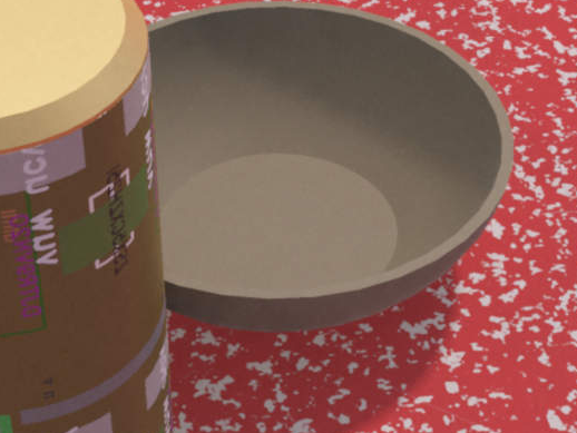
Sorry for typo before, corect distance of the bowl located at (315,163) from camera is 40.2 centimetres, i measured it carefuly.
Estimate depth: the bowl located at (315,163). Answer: 40.2 centimetres.
